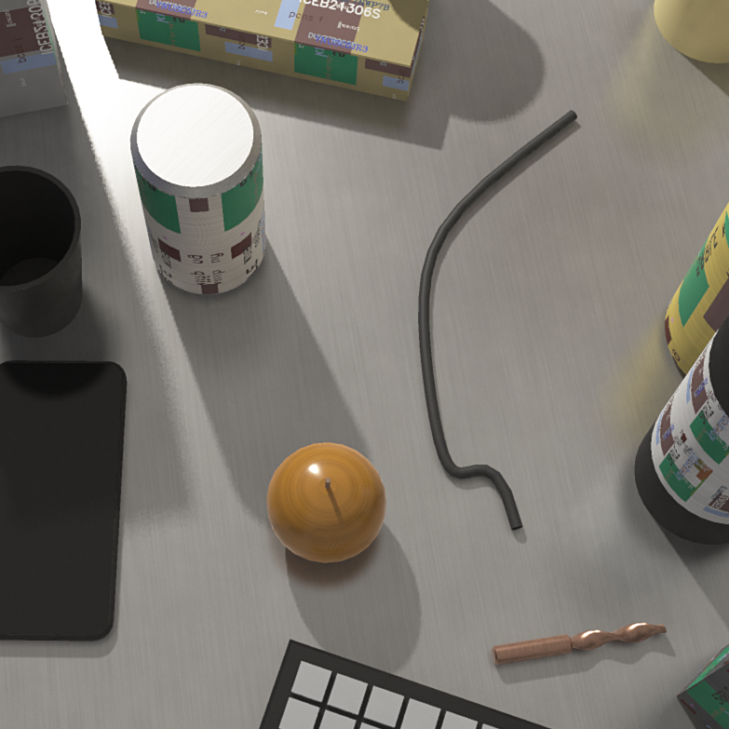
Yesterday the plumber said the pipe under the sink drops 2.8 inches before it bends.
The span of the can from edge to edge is 2.5 inches.
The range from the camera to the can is 27.8 inches.
